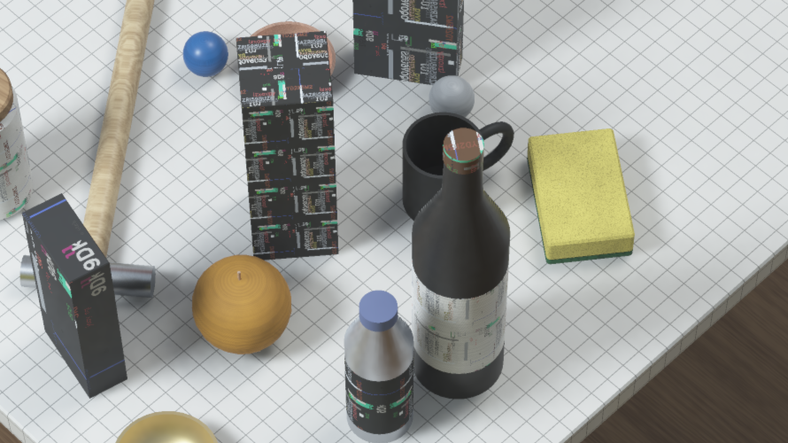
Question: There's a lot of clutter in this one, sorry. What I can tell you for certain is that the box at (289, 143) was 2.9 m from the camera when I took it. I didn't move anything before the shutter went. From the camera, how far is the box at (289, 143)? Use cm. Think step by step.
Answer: Distance = 290.0 cm (as stated)
Answer: 290.0 cm
